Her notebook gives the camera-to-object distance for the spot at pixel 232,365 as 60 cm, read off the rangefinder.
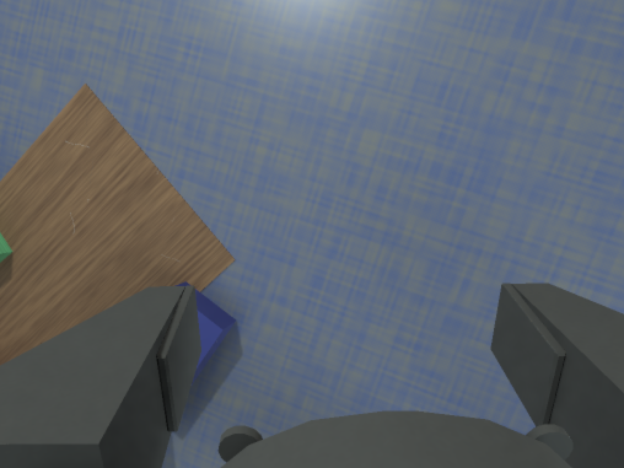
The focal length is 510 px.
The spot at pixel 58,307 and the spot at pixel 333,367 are 36.1 cm apart.
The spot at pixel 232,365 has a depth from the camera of 60 cm.
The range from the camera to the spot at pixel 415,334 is 55.5 cm.
